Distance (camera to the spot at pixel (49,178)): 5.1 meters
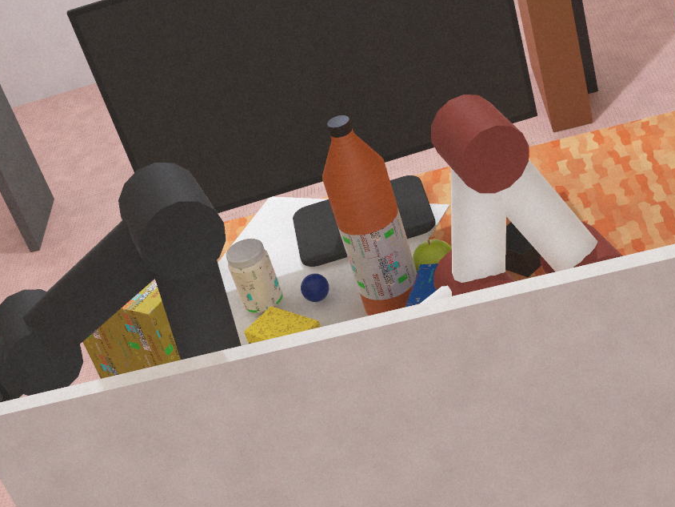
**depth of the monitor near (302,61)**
Approximately 2.19 meters.

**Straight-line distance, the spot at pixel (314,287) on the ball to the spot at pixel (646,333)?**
Approximately 0.88 meters.

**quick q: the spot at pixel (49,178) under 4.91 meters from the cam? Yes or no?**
No.

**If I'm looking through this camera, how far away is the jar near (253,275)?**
Approximately 2.19 meters.

